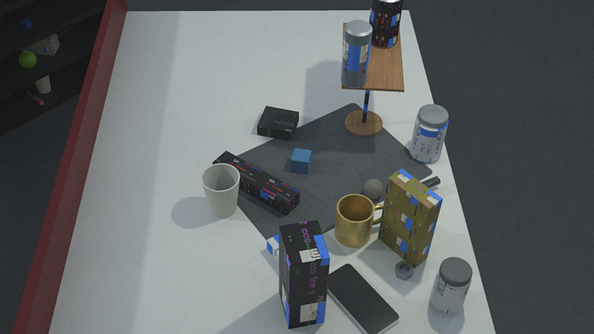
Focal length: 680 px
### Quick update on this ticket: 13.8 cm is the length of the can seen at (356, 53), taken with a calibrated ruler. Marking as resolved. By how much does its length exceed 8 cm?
5.8 cm

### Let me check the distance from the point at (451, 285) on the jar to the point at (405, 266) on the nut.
~13.9 cm

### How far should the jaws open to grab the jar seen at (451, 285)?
~5.9 cm

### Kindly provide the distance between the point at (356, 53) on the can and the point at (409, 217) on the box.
~33 cm

